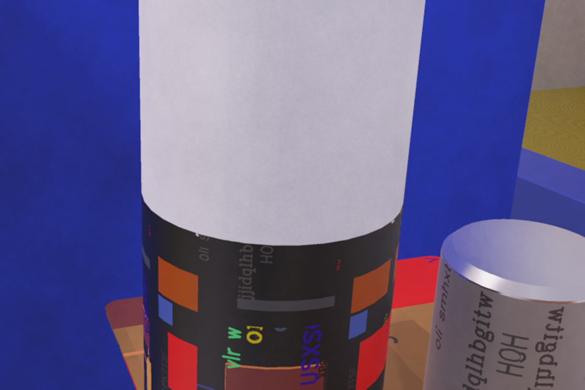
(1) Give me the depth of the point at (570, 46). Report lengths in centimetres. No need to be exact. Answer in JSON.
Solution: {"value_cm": 449}
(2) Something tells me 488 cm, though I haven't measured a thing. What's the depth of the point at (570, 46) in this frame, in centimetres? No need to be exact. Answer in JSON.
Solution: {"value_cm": 449}
